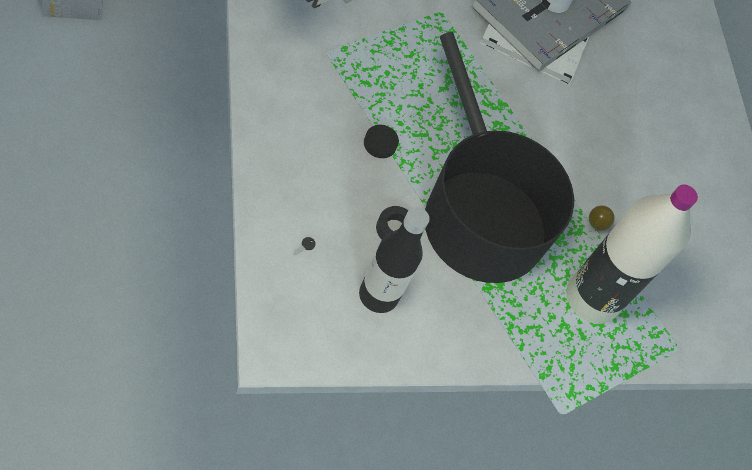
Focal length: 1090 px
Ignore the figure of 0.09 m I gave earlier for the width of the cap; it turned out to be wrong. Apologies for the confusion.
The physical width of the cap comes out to 0.05 m.
